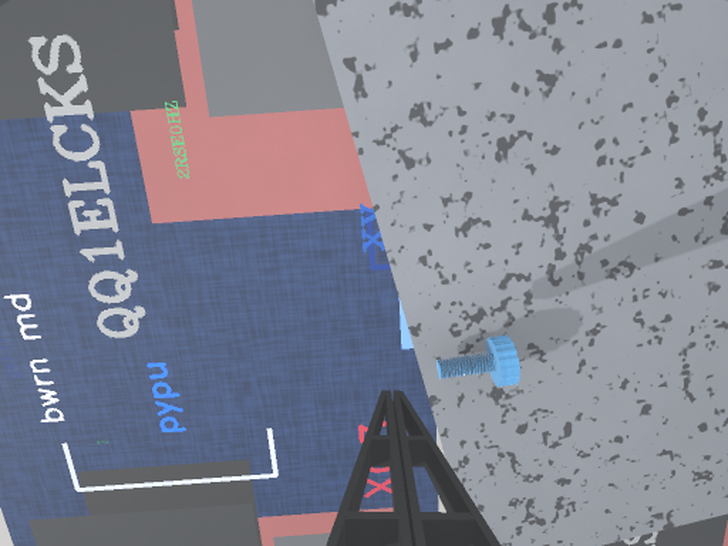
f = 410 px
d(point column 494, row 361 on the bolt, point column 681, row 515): 13.3cm
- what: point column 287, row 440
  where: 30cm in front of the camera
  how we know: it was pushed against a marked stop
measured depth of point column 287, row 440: 30cm
